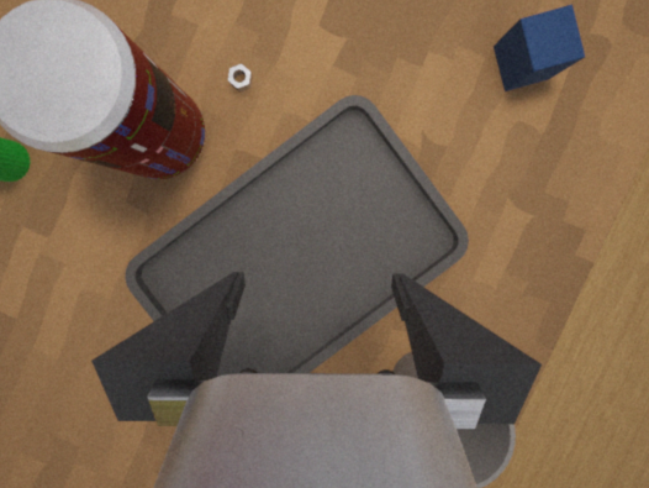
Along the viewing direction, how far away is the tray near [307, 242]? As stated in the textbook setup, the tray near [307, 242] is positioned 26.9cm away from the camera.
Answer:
26.9cm.
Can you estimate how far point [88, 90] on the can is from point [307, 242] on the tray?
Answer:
16.7cm.
